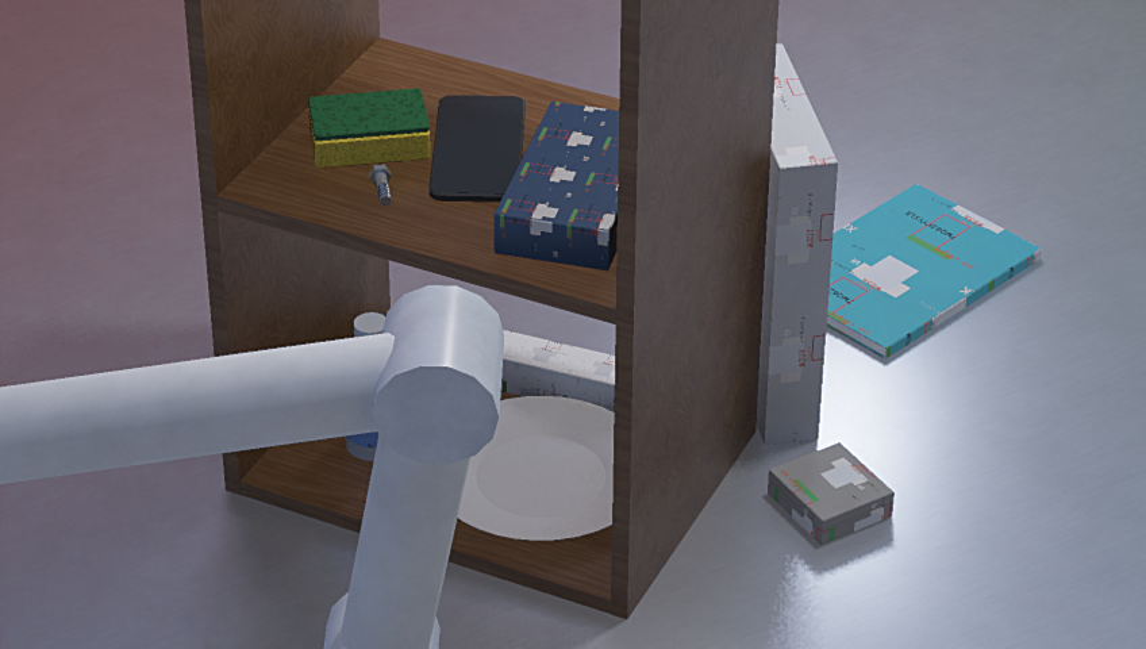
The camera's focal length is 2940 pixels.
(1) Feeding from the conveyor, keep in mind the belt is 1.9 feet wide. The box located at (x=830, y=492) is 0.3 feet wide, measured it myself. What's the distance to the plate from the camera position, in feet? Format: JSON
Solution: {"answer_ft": 9.3}
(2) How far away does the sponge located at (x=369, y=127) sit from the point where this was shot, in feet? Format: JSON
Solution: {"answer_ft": 8.7}
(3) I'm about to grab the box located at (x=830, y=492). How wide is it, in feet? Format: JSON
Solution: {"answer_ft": 0.3}
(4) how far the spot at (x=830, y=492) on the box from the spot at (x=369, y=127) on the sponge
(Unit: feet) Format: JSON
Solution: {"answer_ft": 1.8}
